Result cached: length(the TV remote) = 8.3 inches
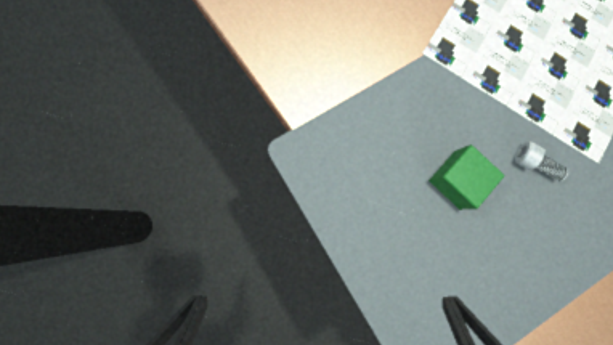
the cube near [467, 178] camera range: 14.2 inches
